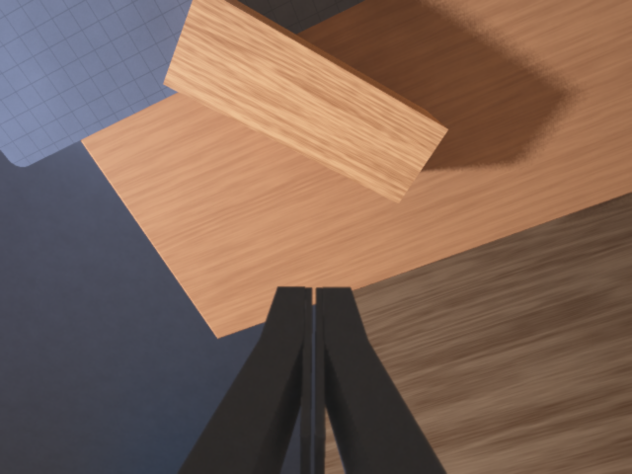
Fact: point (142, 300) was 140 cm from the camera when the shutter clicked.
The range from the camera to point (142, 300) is 140 cm.
